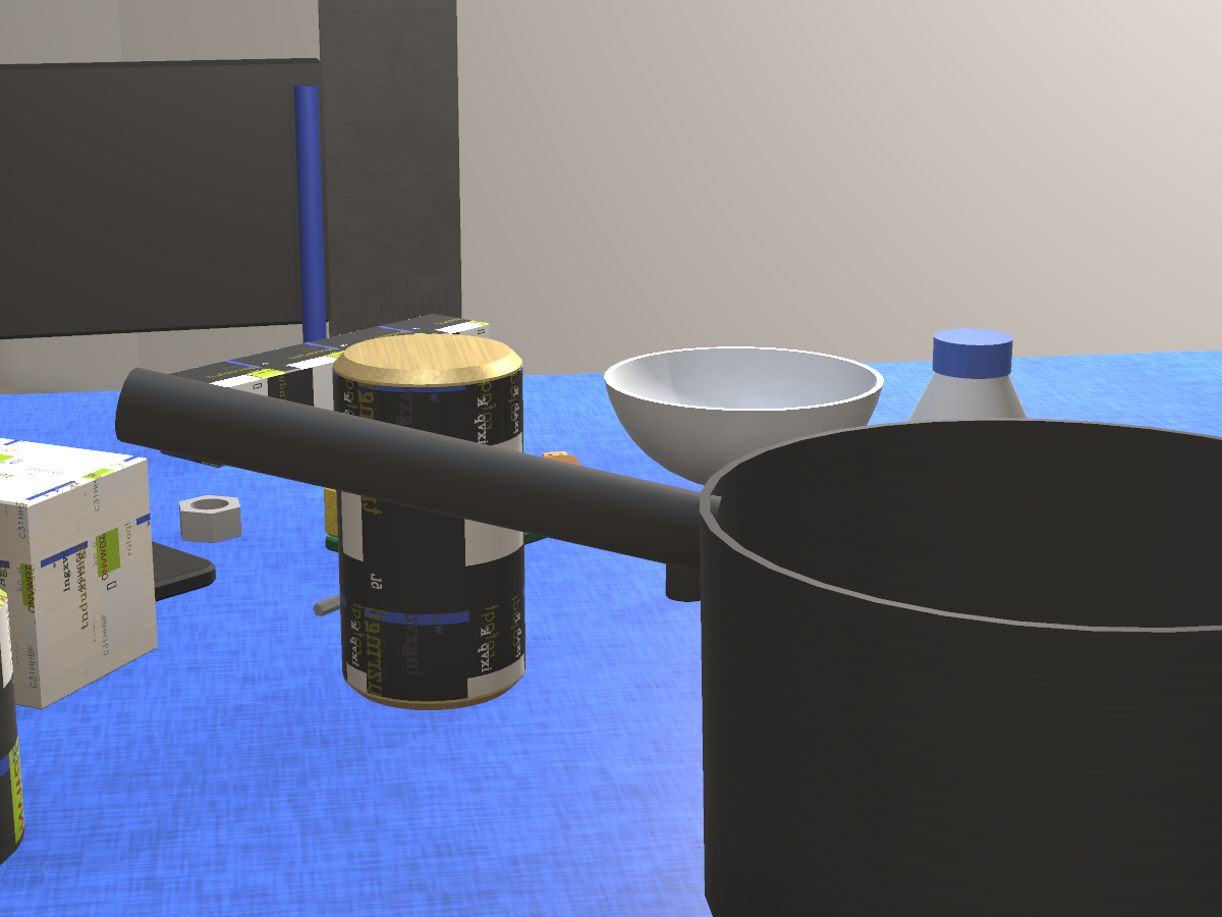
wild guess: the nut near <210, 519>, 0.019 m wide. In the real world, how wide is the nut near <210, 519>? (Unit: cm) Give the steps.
Distance from the camera ~ 93.9 cm
Edge pixels: (180, 519), (240, 519)
Apparent size = 240 - 180 = 60 px
Focal length ~ 2150 px
Physical size = distance from the camera * apparent size / focal length = 93.9 * 60 / 2150 = 2.6 cm
